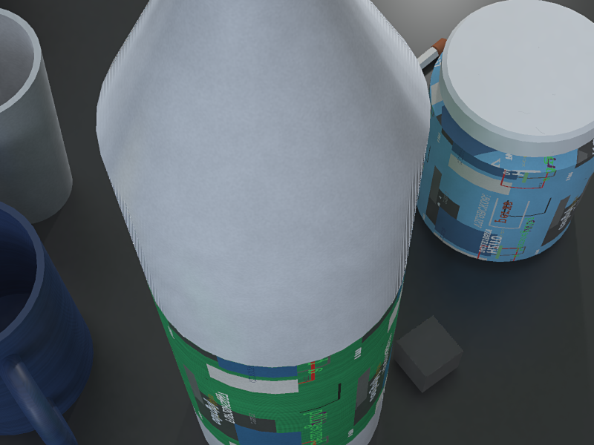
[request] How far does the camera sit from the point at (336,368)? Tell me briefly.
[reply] The depth is 31.8 centimeters.
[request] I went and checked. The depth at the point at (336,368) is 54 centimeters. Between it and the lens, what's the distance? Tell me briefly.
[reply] From what you told me, 54 centimeters.
